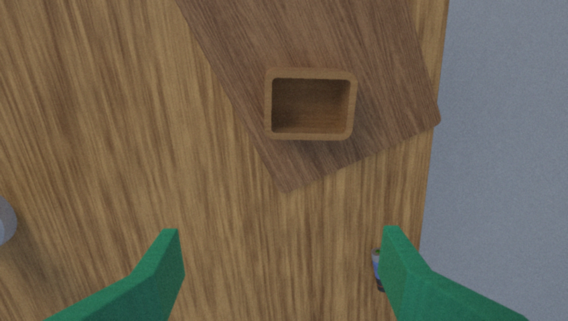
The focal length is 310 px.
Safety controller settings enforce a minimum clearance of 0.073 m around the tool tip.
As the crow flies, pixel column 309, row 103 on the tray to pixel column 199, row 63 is 0.126 m.
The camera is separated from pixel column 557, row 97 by 1.145 m.
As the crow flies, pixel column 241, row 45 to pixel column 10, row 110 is 0.263 m.
